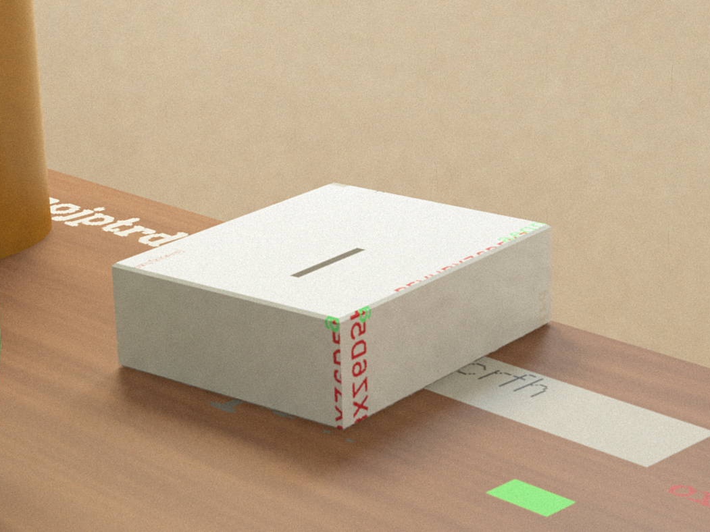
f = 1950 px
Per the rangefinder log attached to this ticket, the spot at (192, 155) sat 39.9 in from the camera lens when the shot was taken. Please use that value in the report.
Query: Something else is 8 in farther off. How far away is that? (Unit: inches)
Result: It works out to 47.9 in.
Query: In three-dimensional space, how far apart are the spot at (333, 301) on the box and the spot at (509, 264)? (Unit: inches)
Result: The straight-line distance between the spot at (333, 301) on the box and the spot at (509, 264) is 2.3 in.
